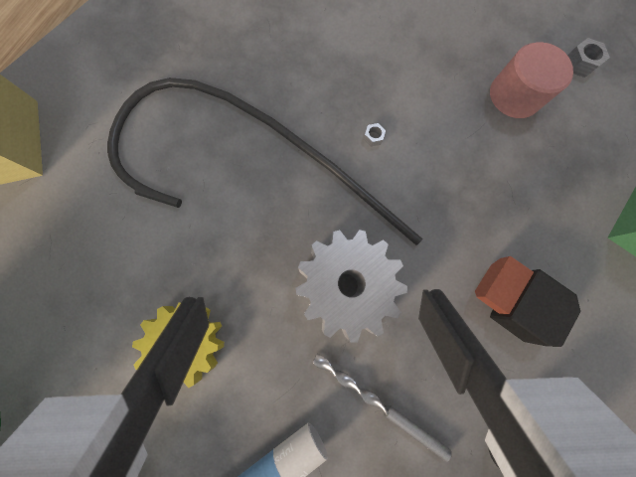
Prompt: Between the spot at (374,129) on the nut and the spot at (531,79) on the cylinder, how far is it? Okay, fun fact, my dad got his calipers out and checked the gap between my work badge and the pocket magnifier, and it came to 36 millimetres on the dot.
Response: 75 millimetres.

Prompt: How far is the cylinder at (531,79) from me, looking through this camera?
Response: 136 millimetres.

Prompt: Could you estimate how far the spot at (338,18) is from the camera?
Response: 167 millimetres.

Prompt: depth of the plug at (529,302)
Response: 120 millimetres.

